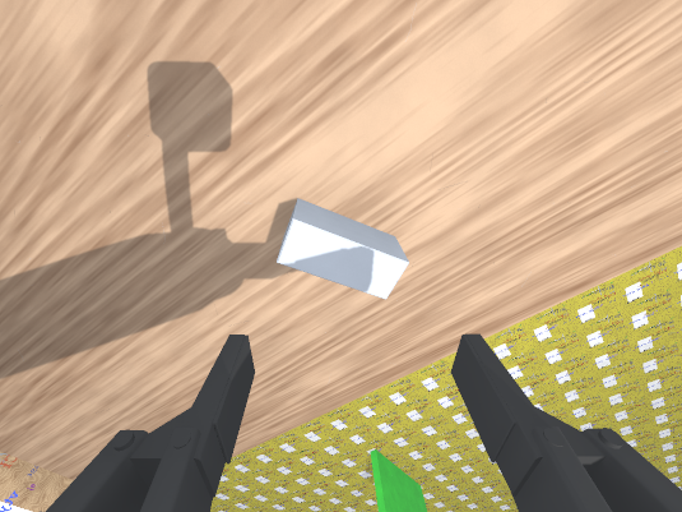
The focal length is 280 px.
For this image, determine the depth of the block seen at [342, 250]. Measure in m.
The camera is 0.206 metres from the block seen at [342, 250].
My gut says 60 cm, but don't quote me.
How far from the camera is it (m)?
Approximately 0.206 metres.
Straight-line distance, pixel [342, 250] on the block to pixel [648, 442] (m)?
It comes to 2.522 metres.
